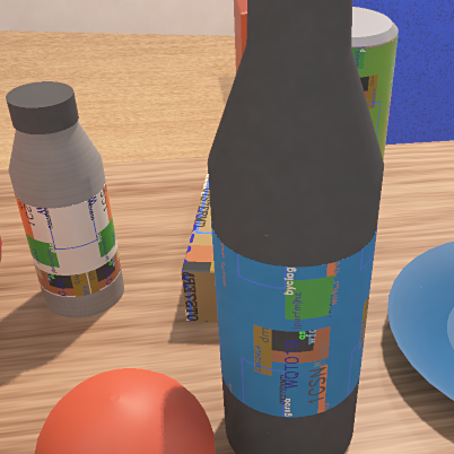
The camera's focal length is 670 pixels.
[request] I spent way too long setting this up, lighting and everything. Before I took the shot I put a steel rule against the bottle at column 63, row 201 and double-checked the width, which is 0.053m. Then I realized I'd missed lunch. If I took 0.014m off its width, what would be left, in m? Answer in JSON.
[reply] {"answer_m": 0.039}
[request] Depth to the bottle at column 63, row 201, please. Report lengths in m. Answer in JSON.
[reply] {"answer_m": 0.4}
